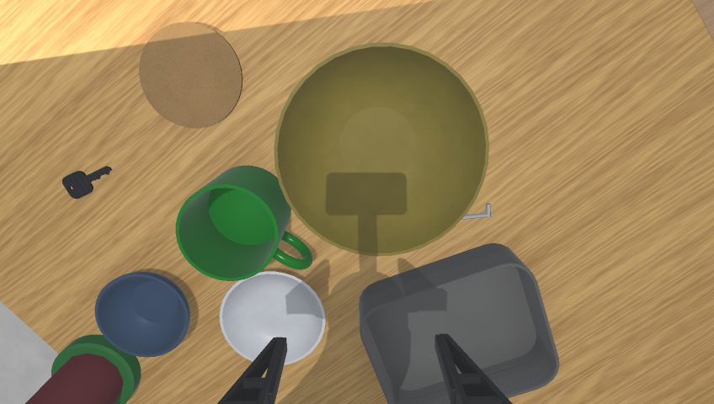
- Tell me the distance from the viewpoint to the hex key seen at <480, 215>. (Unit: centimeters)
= 46.5
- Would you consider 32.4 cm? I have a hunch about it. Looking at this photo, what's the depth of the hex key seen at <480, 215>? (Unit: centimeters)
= 46.5
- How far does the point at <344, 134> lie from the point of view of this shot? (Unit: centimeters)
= 44.2
